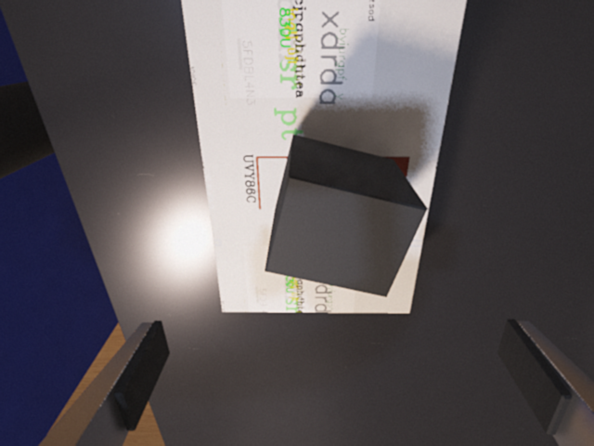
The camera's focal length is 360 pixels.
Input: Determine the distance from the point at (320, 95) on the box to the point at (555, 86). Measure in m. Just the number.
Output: 0.202
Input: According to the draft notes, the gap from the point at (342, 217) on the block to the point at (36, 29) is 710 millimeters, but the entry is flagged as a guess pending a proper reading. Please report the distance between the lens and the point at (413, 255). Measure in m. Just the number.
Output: 0.276
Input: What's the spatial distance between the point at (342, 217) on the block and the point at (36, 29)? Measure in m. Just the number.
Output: 0.28
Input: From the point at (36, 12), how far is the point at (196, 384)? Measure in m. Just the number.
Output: 0.411
